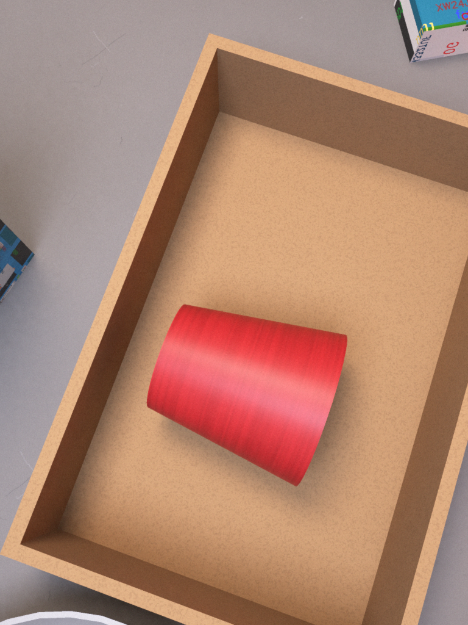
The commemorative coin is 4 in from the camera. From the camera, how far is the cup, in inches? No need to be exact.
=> 13 in
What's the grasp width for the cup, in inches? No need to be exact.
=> 4 in
